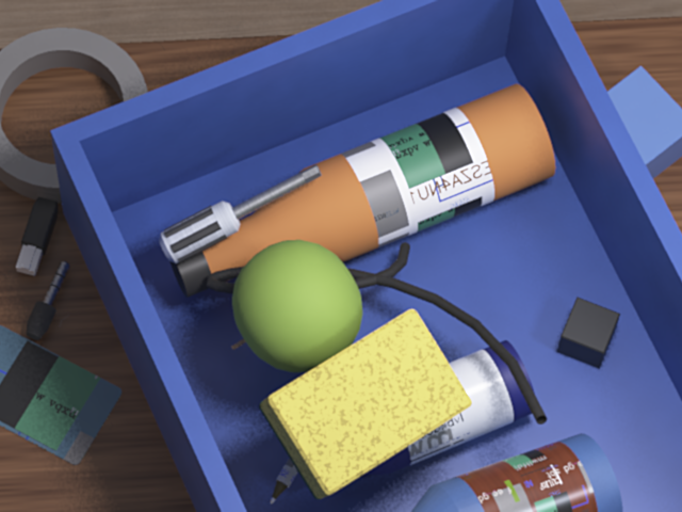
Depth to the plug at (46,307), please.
1.84 meters
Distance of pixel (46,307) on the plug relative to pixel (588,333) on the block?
0.32 meters
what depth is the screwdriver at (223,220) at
1.8 meters
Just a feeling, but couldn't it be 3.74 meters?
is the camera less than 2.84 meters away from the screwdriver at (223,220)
yes
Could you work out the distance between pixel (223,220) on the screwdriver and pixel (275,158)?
0.1 meters
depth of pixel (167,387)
1.71 meters
